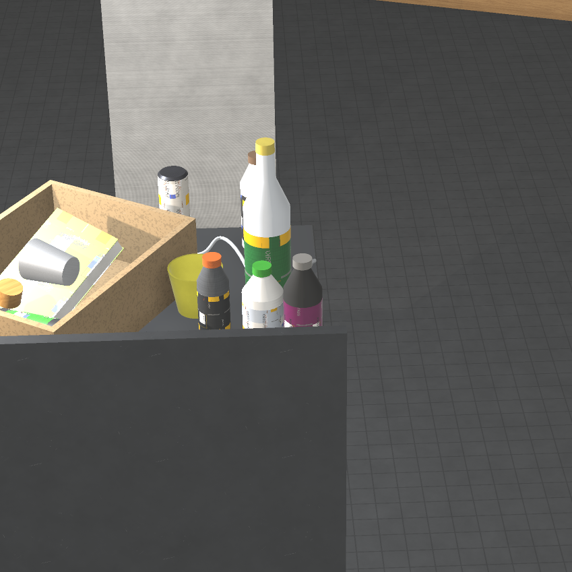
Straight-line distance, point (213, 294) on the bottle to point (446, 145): 2.35 m.
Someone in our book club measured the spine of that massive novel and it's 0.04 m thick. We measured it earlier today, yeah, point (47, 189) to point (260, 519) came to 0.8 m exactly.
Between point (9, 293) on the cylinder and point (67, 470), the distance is 0.39 m.
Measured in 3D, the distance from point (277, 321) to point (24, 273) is 0.42 m.
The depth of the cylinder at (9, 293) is 2.64 m.
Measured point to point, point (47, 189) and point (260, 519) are 0.8 m apart.
